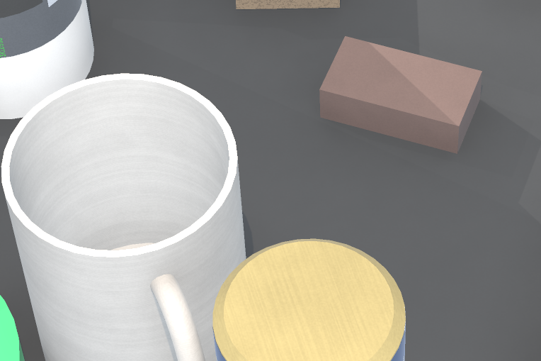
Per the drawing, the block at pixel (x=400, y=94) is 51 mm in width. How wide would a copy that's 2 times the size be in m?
0.102
